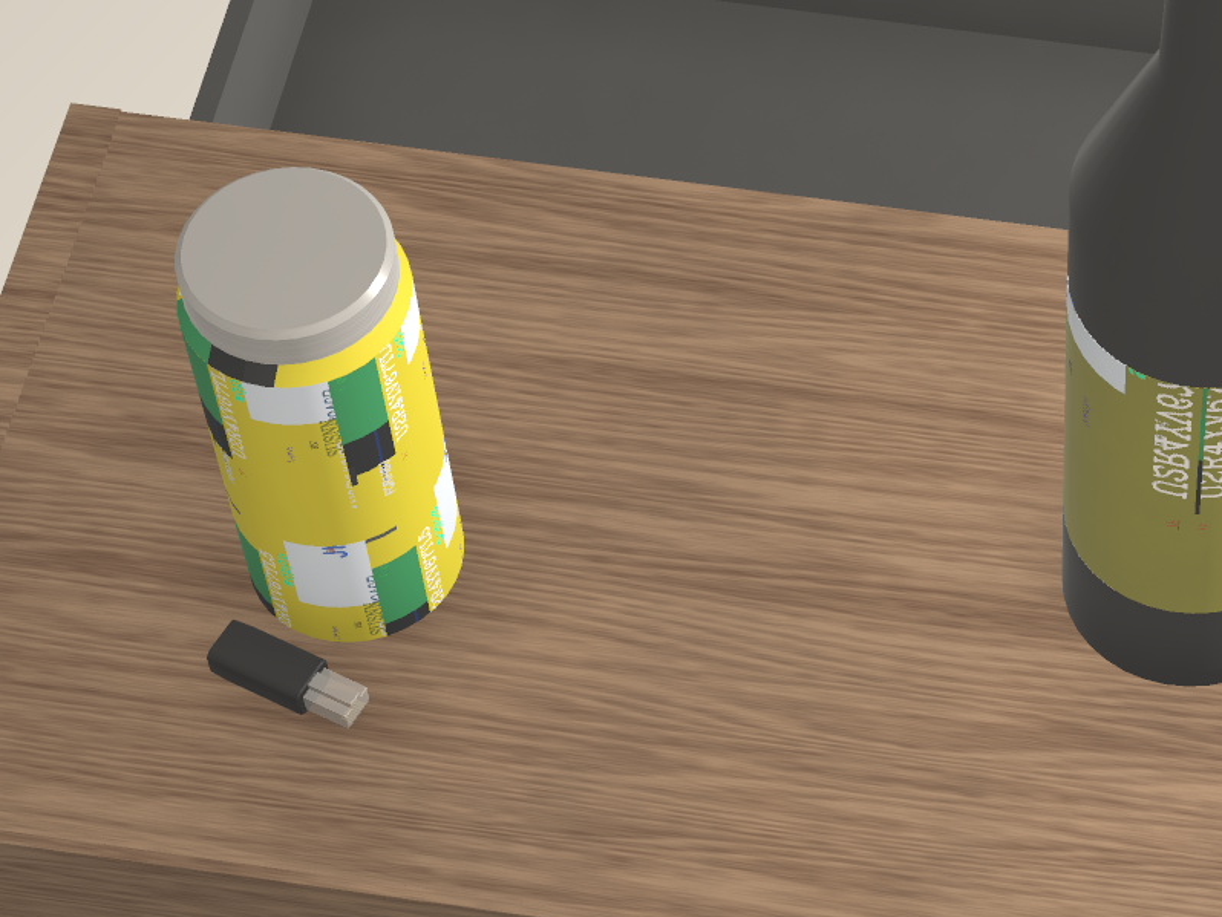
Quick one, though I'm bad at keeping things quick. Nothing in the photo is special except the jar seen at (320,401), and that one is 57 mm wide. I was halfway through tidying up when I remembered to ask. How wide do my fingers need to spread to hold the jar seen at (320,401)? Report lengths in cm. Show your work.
Actual span = 5.7 cm, as given
Answer: 5.7 cm
